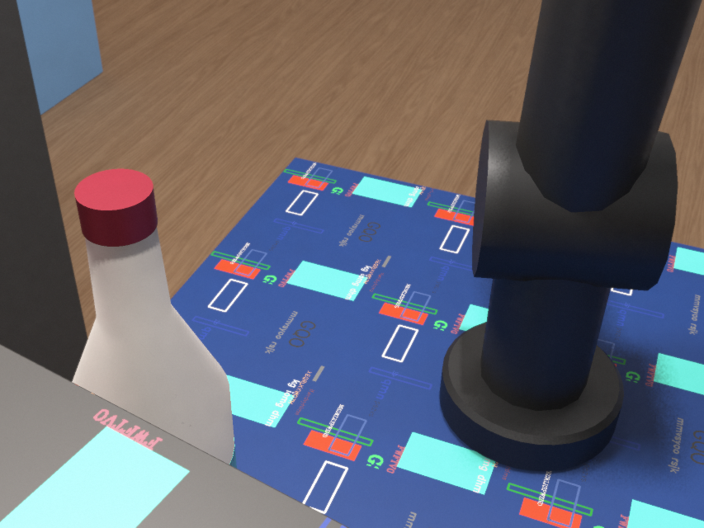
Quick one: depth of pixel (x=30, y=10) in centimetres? Pixel (x=30, y=10) sits about 217.2 cm away.
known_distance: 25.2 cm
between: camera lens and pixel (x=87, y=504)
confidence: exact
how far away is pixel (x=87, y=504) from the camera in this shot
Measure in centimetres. The camera is 25.2 cm from pixel (x=87, y=504).
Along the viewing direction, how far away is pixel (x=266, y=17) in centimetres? It's 284.4 cm away.
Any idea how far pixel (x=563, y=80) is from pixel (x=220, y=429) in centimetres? Straight line: 24.3 cm.
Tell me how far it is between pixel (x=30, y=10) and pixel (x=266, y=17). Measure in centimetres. It comes to 86 cm.
